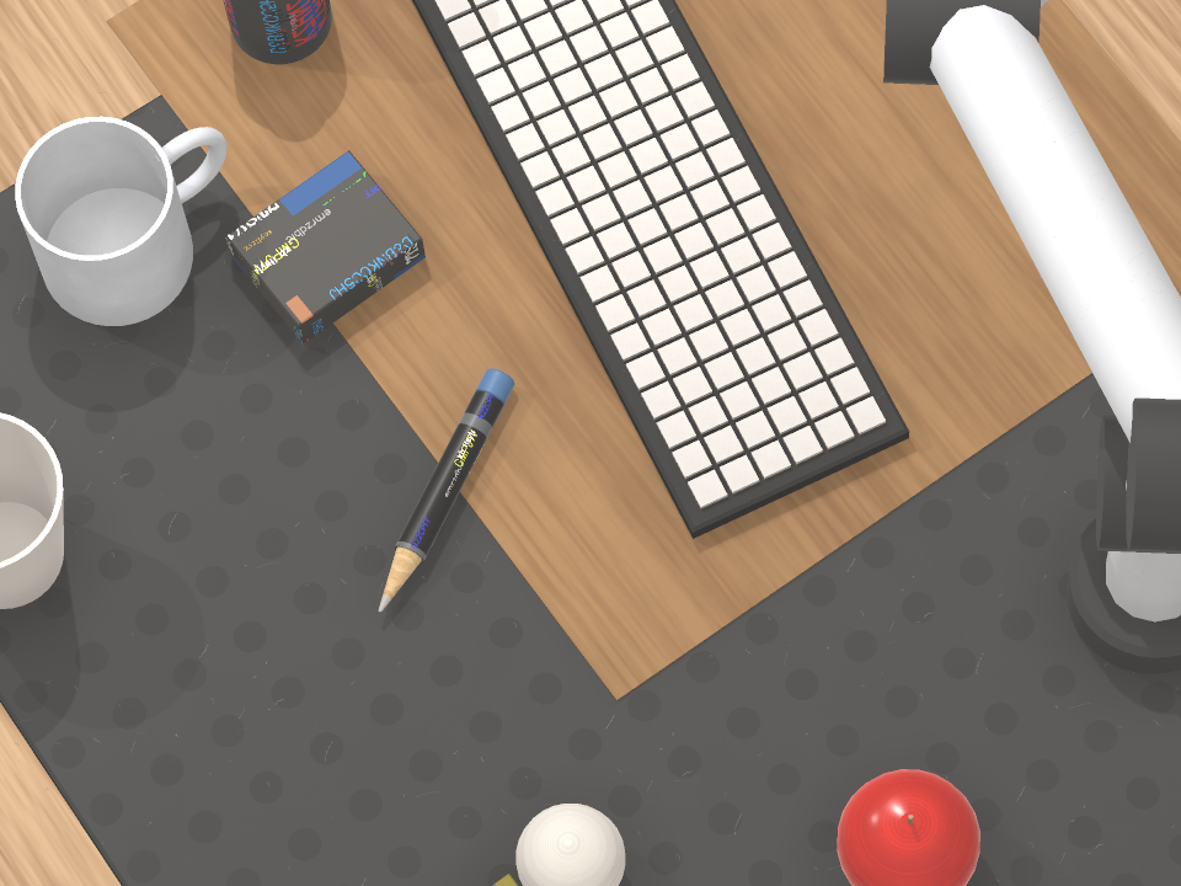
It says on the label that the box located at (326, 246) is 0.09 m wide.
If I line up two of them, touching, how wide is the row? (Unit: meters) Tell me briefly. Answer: It works out to 0.18 m.
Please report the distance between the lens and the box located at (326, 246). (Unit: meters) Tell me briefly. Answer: That's 2.66 m.
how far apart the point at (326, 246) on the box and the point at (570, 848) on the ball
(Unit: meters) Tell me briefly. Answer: 0.39 m
